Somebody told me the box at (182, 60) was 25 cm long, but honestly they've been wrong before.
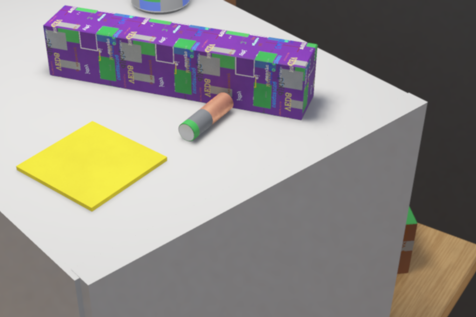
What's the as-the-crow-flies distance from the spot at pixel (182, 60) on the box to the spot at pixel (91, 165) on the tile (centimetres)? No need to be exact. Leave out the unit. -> 11
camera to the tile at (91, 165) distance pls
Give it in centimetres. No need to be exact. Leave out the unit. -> 59
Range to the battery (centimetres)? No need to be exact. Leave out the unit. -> 61
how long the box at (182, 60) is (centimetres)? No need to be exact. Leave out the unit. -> 21
